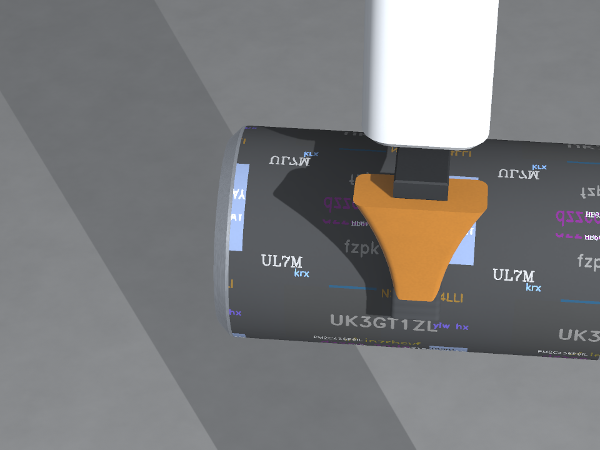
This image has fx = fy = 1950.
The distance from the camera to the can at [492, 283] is 57.2 cm.
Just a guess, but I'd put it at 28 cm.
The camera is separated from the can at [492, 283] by 57.2 cm.
